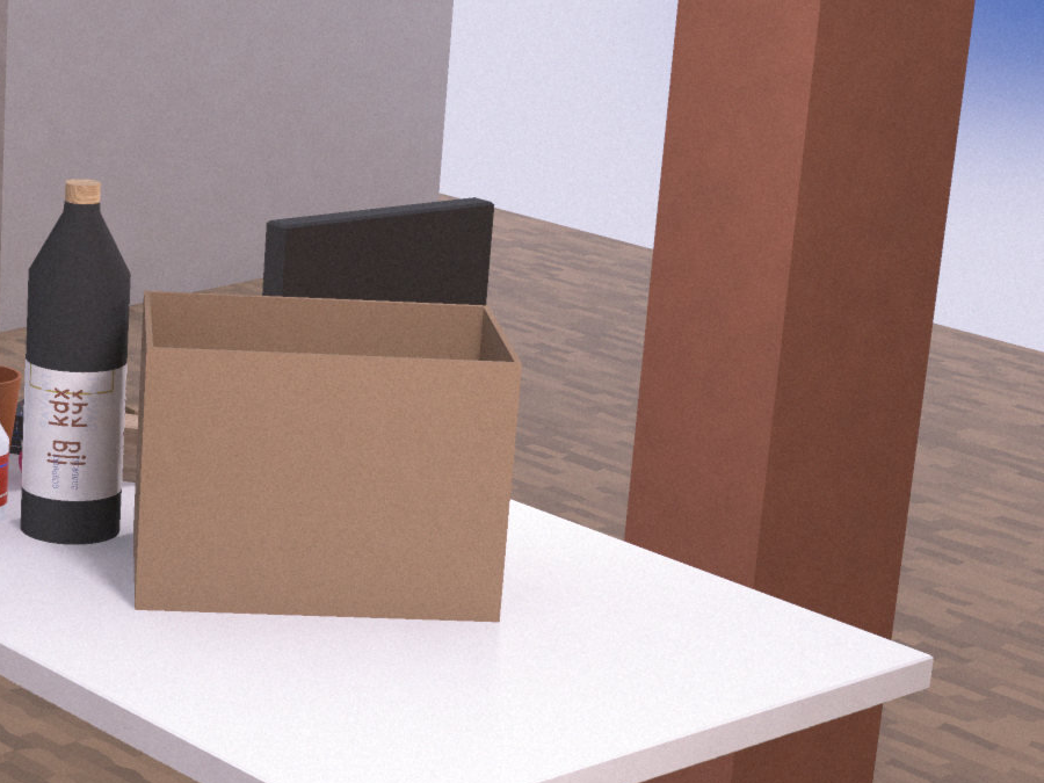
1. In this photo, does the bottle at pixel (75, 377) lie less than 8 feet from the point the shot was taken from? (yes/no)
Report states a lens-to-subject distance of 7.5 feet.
Yes.
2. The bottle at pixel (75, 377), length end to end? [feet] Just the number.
1
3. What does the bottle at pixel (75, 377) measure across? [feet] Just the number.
0.3
